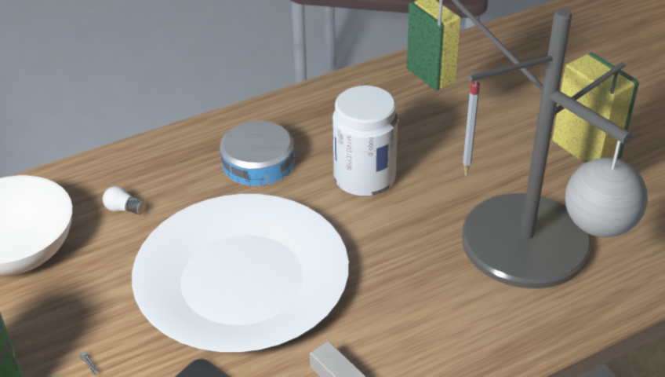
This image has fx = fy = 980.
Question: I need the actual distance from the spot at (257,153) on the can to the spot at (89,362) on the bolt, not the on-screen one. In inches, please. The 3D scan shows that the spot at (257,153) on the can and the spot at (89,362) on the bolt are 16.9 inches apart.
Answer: 16.9 inches.

